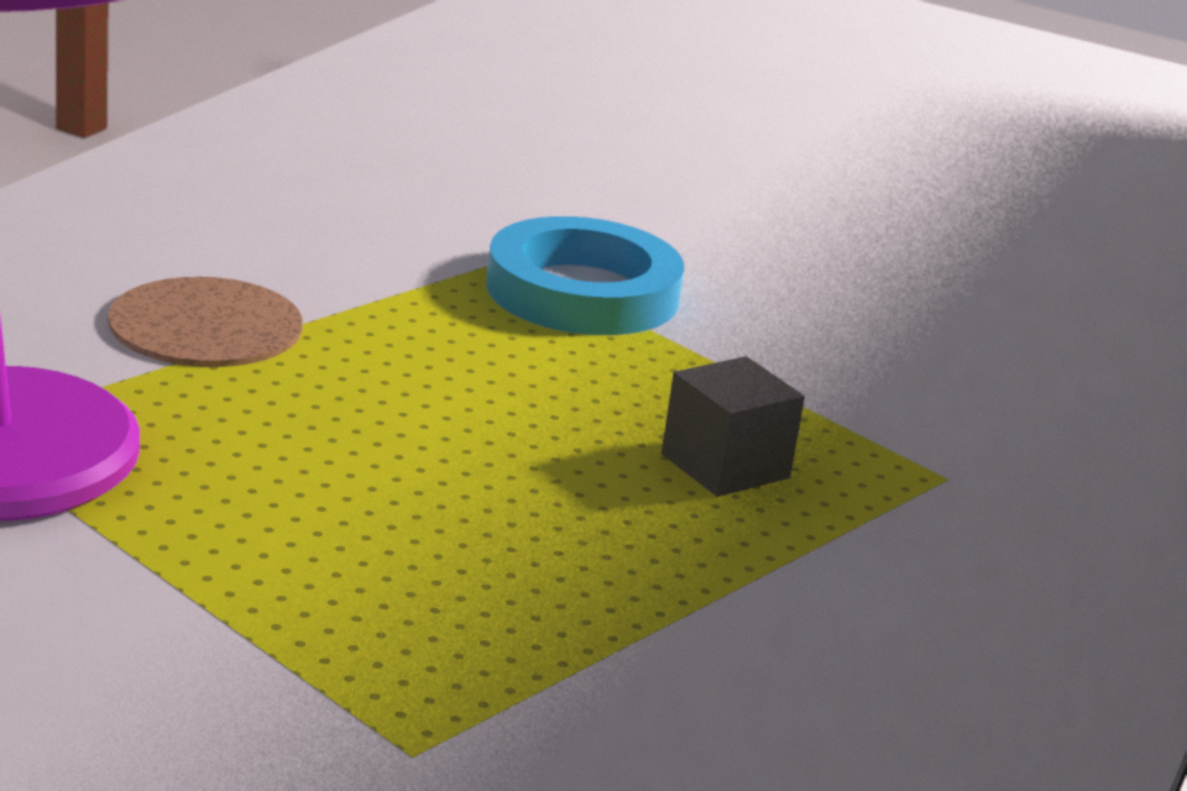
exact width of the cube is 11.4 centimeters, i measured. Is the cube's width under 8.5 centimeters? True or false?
False.

